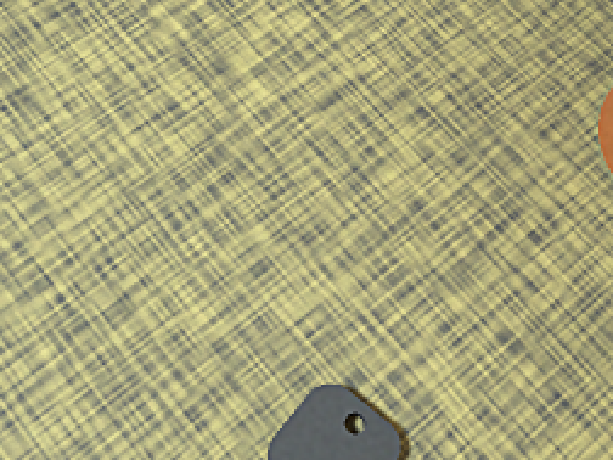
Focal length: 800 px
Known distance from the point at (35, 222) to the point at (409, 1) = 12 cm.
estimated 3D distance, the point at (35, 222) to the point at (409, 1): 12 cm
